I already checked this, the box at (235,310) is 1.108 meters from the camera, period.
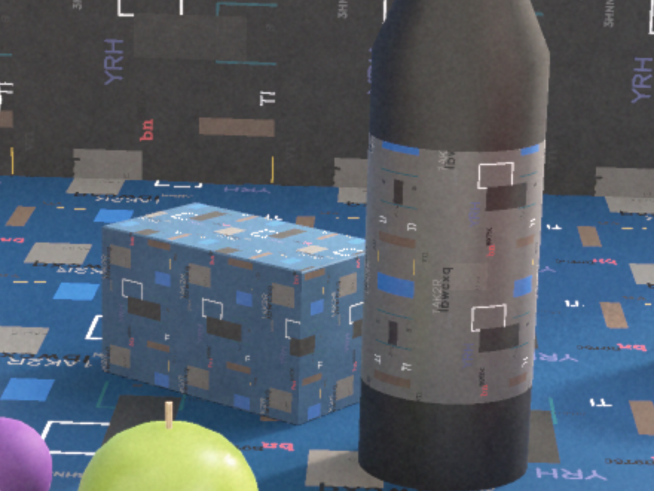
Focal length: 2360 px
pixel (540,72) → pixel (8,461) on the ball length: 0.273 meters
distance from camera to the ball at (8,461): 0.947 meters
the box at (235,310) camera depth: 1.108 meters
